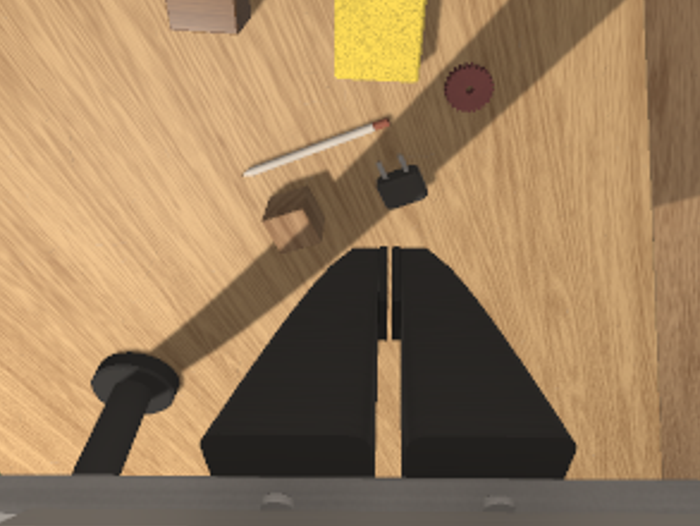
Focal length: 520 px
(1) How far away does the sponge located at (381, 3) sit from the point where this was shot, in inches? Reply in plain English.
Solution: The camera is 12.6 inches from the sponge located at (381, 3).
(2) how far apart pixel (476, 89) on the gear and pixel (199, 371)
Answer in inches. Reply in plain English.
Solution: They're about 17.5 inches apart.
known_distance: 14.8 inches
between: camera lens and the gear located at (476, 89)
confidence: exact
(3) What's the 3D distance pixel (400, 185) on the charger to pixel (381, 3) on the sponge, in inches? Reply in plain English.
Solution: I get 5.8 inches.
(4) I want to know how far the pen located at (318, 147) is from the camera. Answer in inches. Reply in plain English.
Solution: Depth: 16.5 inches.
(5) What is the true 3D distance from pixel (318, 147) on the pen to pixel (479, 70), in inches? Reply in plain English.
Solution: Straight line: 5.5 inches.
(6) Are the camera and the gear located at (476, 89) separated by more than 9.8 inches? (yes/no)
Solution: yes
